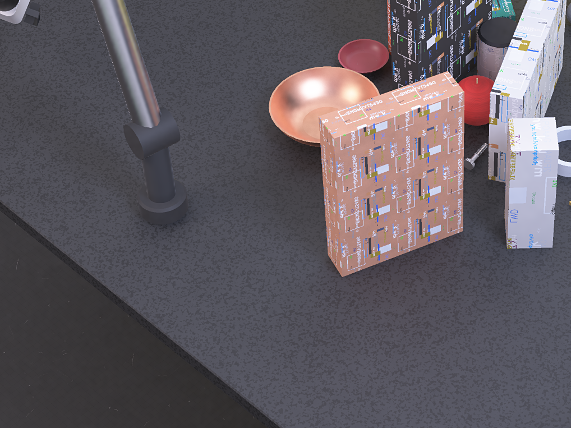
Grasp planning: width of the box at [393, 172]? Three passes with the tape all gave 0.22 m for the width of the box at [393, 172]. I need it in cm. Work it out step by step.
Actual span ≈ 22.0 cm, as given
Answer: 22.0 cm
